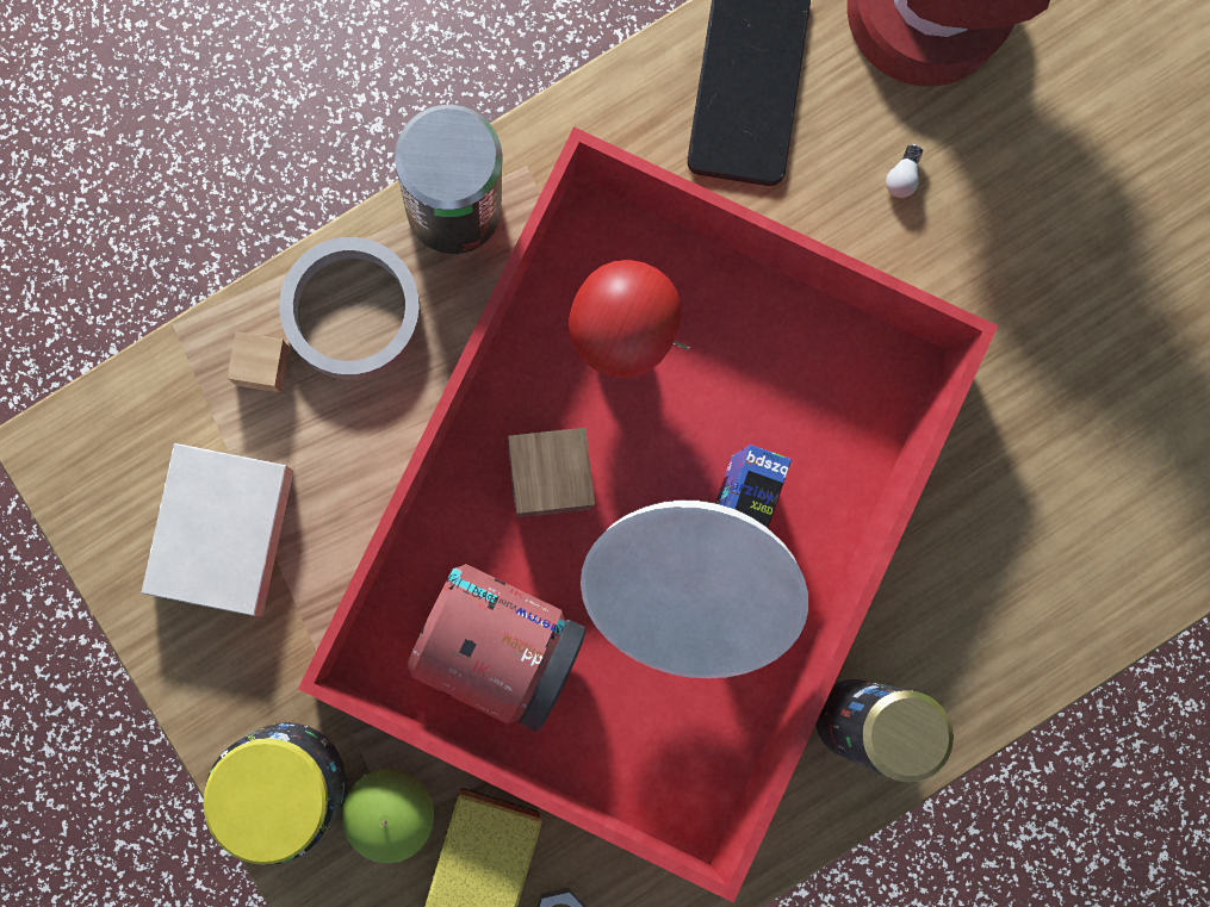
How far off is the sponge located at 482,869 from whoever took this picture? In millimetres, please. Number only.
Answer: 924
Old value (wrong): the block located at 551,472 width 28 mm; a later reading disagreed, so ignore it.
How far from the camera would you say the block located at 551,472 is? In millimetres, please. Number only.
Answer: 930
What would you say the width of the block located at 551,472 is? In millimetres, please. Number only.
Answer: 50
